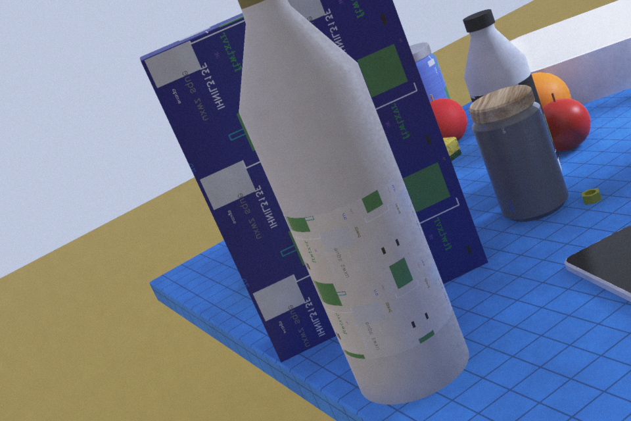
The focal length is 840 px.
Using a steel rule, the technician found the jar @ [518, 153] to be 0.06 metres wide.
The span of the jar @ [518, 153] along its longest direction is 0.12 metres.
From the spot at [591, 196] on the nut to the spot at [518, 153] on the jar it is 0.074 metres.
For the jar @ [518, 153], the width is 0.06 metres.
